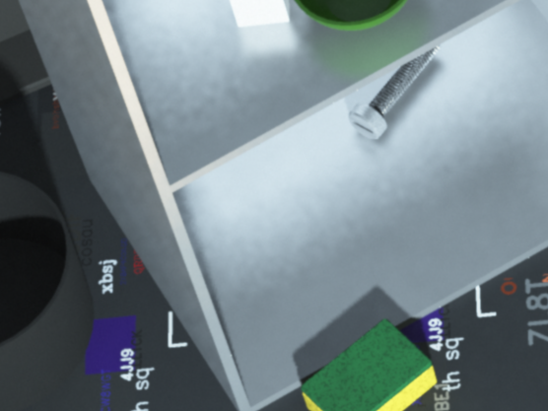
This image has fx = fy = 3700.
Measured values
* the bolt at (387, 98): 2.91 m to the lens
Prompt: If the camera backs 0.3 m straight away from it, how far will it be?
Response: That comes to 3.21 m.

